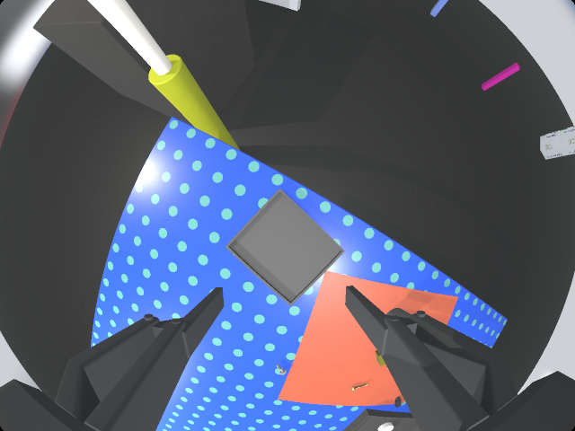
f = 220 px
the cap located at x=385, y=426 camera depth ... 0.396 m
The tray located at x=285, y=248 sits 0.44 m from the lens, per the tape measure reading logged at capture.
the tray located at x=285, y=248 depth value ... 0.44 m
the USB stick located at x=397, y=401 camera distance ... 0.443 m
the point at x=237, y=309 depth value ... 0.442 m
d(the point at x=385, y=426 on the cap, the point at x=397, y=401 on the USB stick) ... 0.126 m
